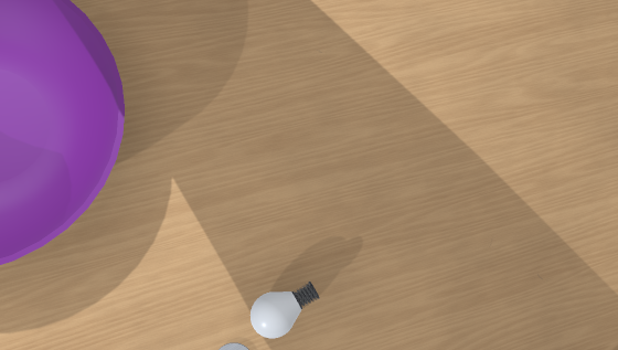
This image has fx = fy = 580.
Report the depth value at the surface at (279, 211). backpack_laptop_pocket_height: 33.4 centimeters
Approx. 35.1 centimeters.
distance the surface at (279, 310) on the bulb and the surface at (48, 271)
Approx. 12.8 centimeters.
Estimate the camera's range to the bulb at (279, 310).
Approx. 32.1 centimeters.
